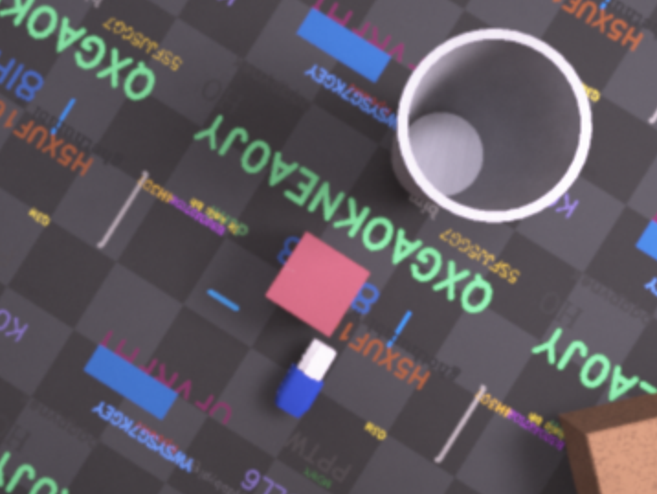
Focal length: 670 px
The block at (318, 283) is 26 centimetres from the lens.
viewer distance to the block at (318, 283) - 26 centimetres.
